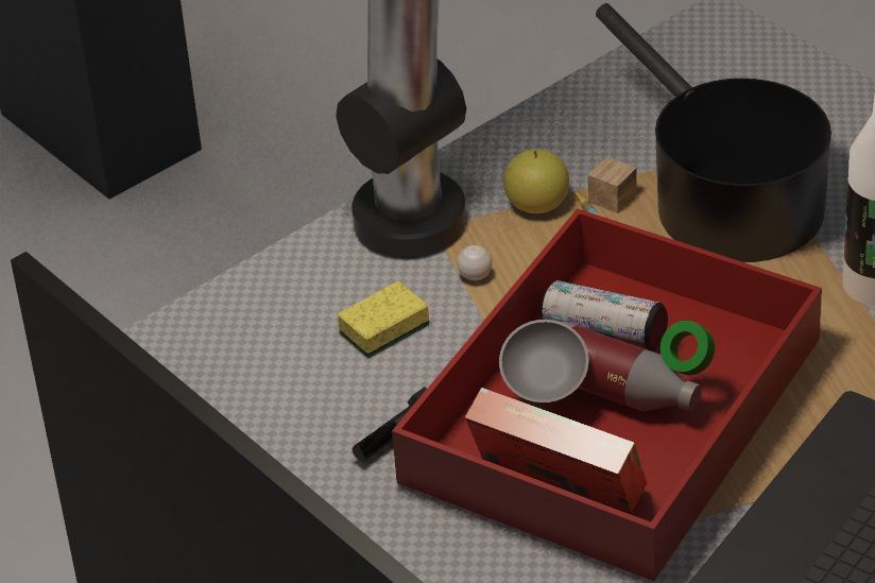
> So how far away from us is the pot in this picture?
3.13m
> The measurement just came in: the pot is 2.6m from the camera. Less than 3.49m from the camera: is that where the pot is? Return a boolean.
true
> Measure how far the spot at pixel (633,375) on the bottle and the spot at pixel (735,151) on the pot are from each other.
0.38m
